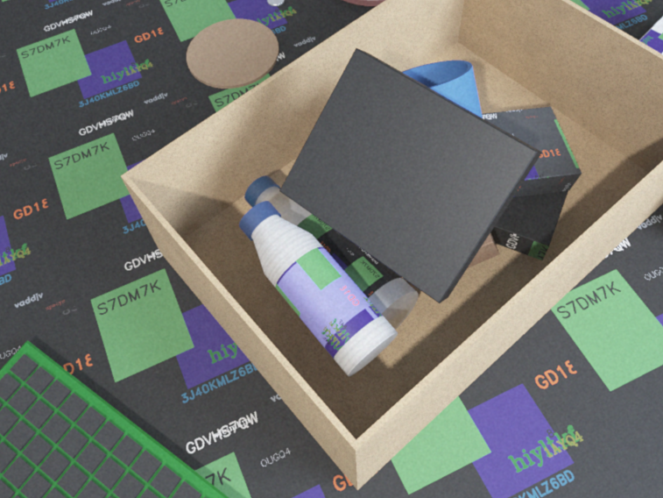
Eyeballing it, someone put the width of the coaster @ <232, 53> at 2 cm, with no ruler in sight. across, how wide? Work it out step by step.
Distance ≈ 73.3 cm
Opposite edges: (186, 53), (278, 53)
Apparent span = 278 - 186 = 92 px
Focal length ≈ 680 px
Real span = distance × apparent span / focal length = 73.3 × 92 / 680 = 9.9 cm
